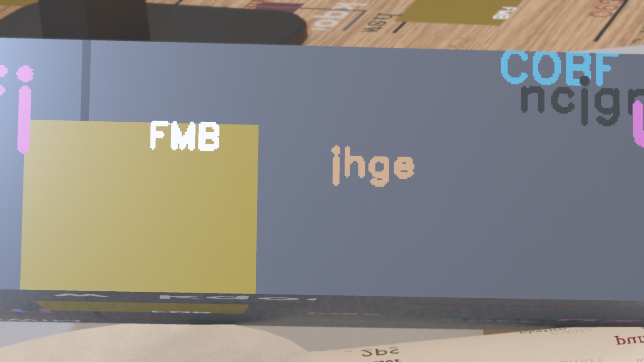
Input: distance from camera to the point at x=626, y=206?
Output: Approximately 0.491 m
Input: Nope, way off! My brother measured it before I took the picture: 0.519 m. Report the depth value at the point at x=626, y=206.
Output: 0.519 m
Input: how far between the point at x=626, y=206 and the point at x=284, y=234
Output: Approximately 0.083 m
